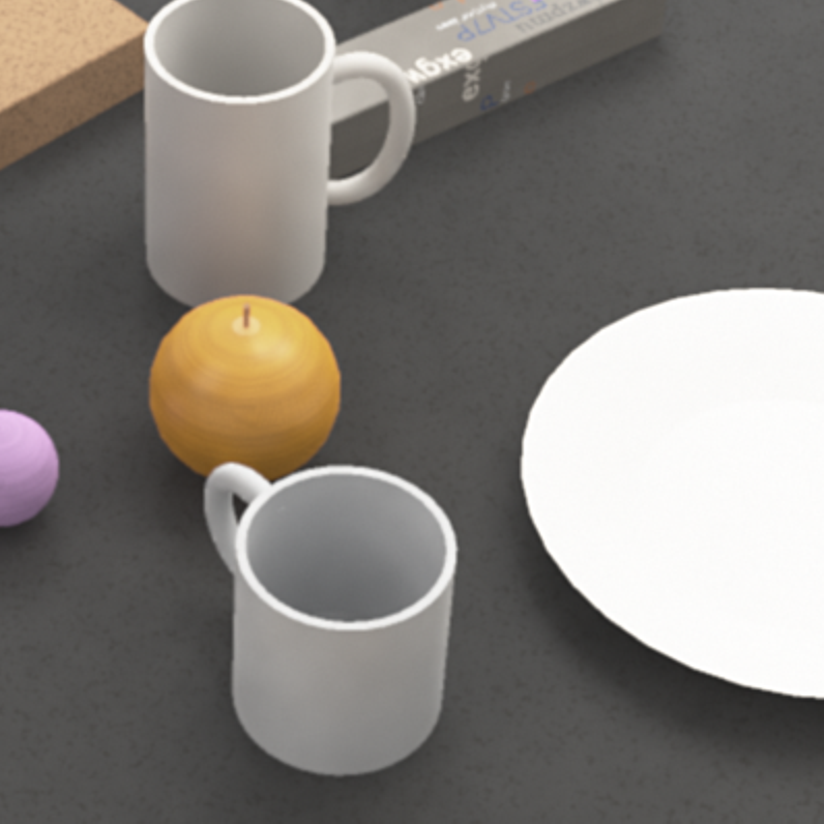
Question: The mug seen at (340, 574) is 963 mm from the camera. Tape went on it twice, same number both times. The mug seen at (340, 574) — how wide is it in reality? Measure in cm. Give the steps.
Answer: Distance = 96.3 cm (your figure)
Edges: (234, 619), (448, 619)
Size in the image = 448 - 234 = 214 px
Focal length ≈ 2890 px
Real size = distance × size in the image / focal length = 96.3 × 214 / 2890 = 7.1 cm
